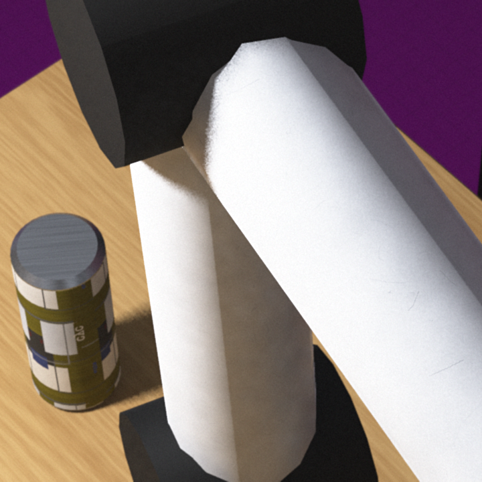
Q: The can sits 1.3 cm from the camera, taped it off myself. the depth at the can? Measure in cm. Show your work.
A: 1.3 cm can't be right, so I'll go by the picture.
Physical span ≈ 5.2 cm
Edge pixels: (21, 319), (112, 304)
Span in pixels = √((112 - 21)² + (319 - 304)²) = 92 px
Focal length ≈ 2320 px
Depth = focal length × physical span / span in pixels = 2320 × 5.2 / 92 = 131.1 cm
